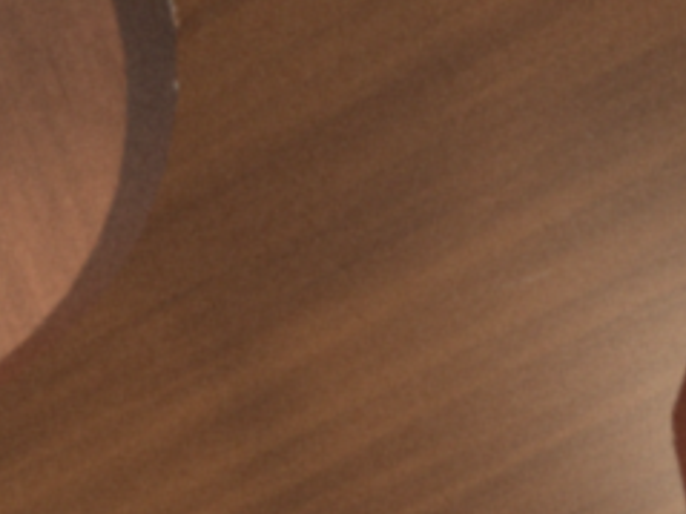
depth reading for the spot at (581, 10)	23.4 cm
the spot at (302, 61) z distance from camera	22.8 cm
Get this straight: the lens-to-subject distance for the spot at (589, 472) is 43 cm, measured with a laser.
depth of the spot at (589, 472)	43 cm
